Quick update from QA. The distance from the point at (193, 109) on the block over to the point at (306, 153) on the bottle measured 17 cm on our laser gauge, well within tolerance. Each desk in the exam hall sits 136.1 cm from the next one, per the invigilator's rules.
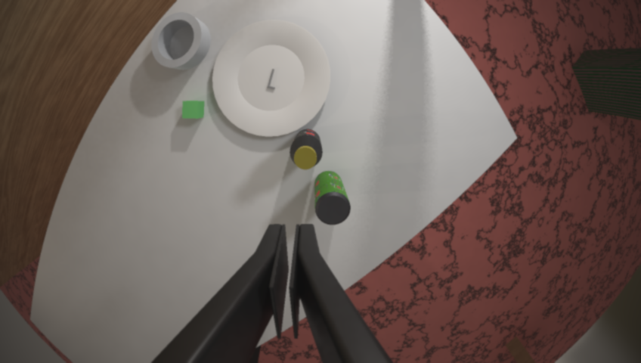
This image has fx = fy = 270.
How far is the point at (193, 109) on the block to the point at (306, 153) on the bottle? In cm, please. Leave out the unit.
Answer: 17
